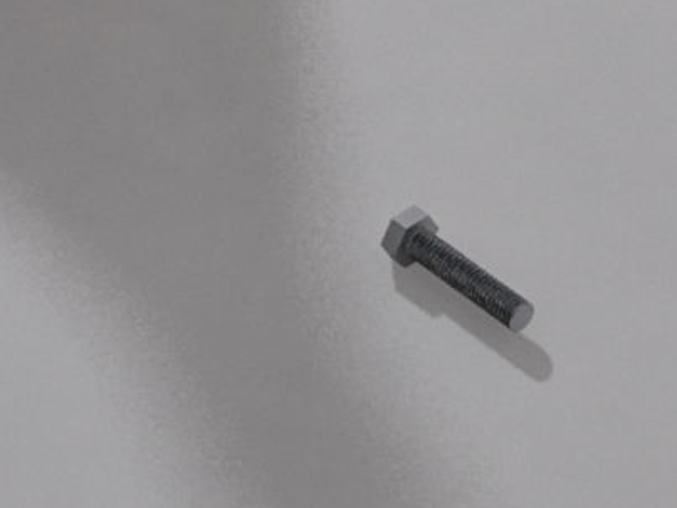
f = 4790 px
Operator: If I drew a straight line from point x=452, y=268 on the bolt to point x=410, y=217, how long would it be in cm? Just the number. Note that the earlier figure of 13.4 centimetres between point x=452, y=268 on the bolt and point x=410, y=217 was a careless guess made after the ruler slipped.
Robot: 1.3
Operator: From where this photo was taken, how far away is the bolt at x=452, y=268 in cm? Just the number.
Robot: 83.2
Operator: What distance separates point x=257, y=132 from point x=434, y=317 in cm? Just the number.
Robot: 5.8
